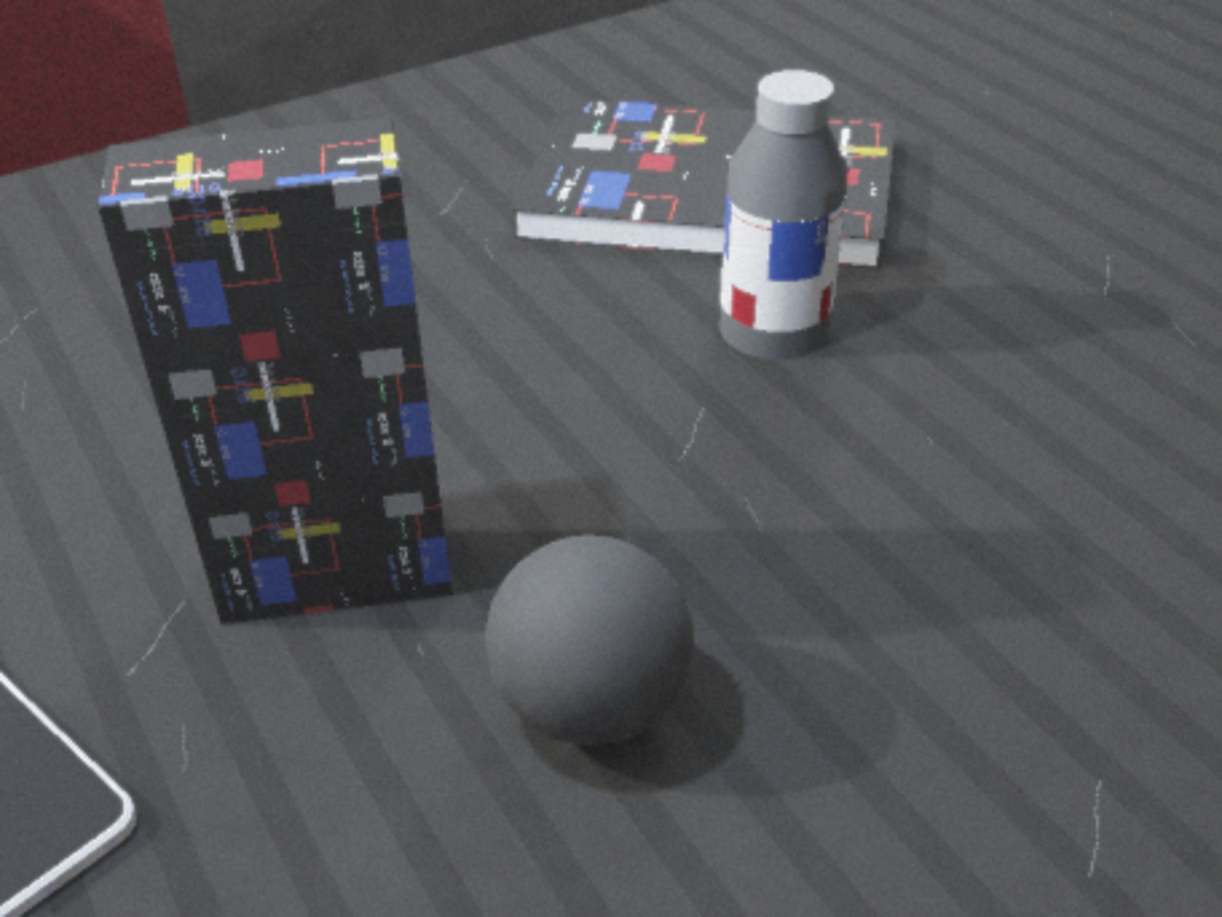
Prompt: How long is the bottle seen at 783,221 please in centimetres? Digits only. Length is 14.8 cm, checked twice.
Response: 14.8

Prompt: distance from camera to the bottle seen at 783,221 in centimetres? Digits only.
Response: 70.6

